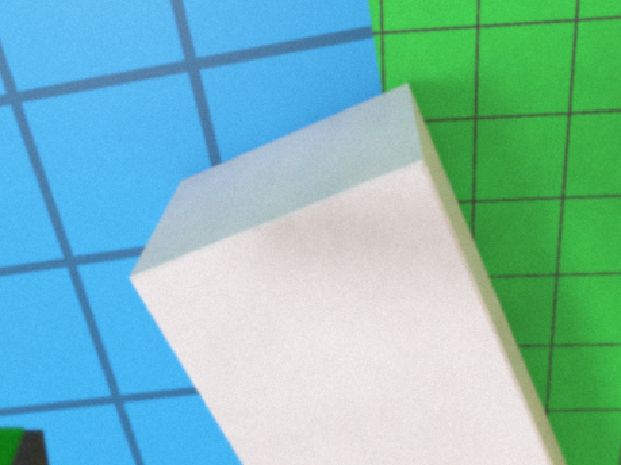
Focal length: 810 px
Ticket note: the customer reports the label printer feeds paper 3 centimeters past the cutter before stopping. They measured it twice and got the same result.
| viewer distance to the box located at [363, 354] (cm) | 17 |
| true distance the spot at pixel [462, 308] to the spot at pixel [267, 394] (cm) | 5 |
